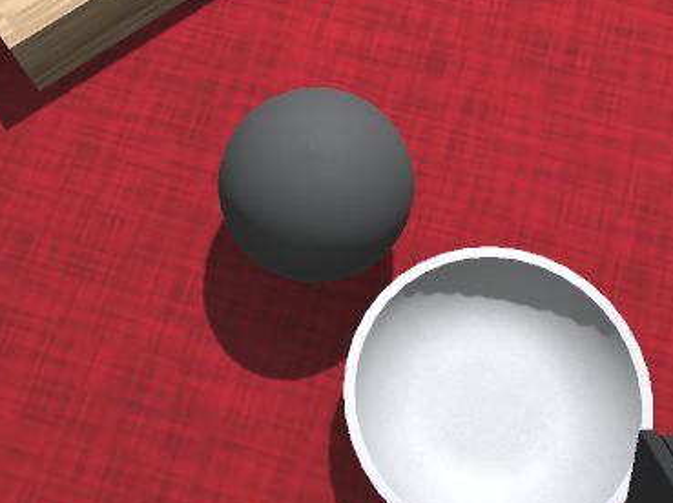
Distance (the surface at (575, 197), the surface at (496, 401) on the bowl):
7.2cm.
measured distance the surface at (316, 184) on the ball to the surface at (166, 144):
8.3cm.
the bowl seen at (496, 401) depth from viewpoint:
25cm.
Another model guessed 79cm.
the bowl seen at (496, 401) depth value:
25cm.
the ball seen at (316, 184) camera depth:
21.5cm.
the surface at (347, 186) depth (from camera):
21.6cm.
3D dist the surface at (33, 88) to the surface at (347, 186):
13.3cm.
